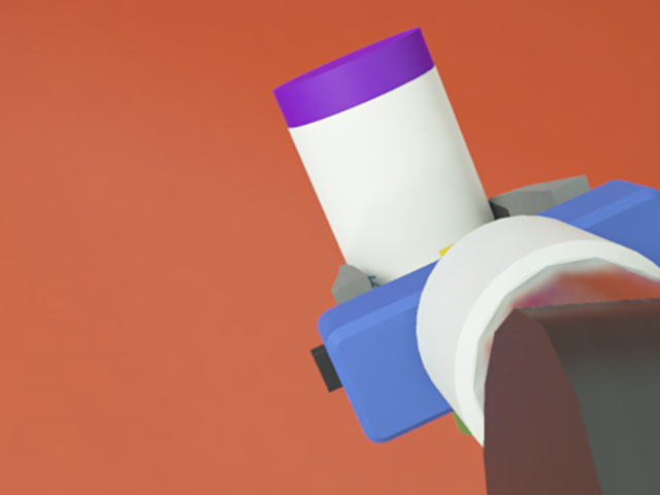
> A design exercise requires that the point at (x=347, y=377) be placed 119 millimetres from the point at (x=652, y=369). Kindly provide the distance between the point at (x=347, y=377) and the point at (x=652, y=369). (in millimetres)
136
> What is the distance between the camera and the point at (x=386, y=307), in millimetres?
249
